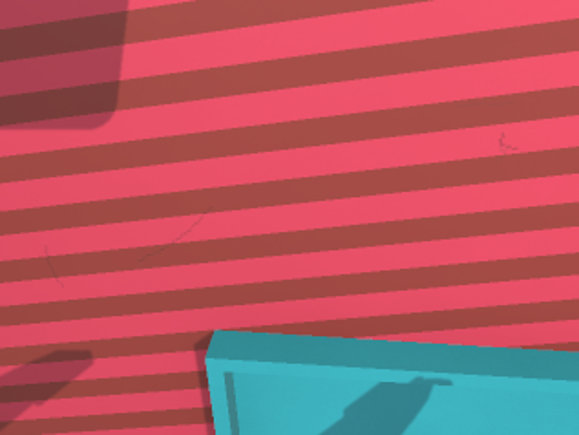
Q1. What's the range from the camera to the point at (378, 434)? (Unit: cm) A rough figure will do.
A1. Somewhere near 23 centimeters.

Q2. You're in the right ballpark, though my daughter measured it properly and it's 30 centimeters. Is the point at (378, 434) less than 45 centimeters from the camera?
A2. Yes

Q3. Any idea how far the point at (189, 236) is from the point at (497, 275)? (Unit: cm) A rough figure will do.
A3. It comes to 10 centimeters.

